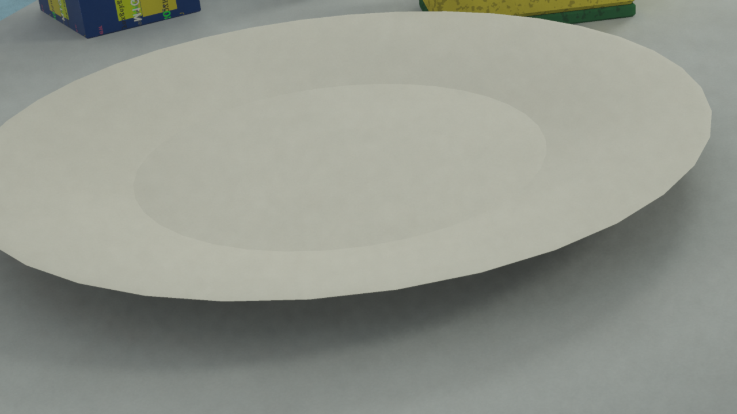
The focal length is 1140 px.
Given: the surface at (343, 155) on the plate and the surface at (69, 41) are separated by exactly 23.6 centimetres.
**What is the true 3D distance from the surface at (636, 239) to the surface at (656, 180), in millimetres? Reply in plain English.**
As the crow flies, the surface at (636, 239) to the surface at (656, 180) is 19 millimetres.

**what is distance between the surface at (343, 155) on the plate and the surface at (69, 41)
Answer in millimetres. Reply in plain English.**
The distance from the surface at (343, 155) on the plate to the surface at (69, 41) is 236 millimetres.

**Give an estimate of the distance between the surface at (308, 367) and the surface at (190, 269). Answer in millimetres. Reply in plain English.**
The 3D distance between the surface at (308, 367) and the surface at (190, 269) comes to 49 millimetres.

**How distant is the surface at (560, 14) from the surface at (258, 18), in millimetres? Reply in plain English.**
From the surface at (258, 18) to the surface at (560, 14) it is 156 millimetres.

